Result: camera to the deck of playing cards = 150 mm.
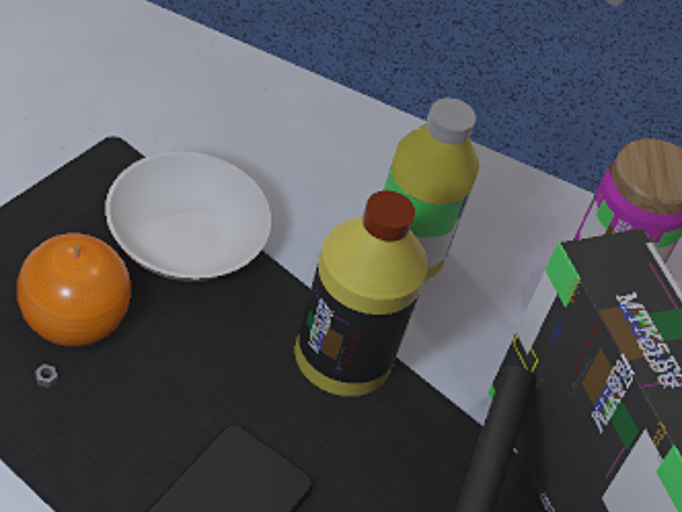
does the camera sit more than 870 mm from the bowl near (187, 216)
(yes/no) Yes
